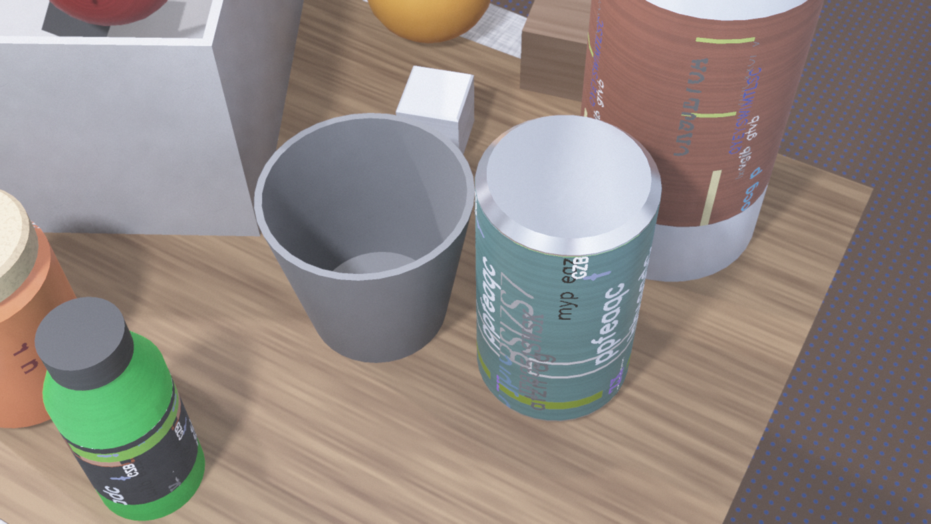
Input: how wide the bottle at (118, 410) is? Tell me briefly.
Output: It's about 43 millimetres across.
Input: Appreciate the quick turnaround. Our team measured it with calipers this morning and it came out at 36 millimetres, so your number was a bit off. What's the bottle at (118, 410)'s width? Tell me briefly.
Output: 36 millimetres
